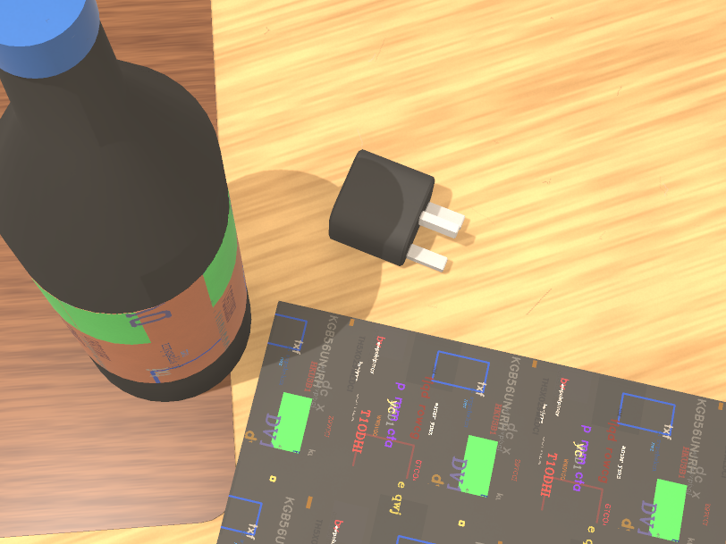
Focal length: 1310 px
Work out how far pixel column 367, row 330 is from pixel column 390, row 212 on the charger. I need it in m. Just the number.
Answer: 0.053
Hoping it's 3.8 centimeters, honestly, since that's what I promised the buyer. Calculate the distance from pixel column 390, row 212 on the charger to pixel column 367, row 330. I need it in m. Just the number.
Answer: 0.053
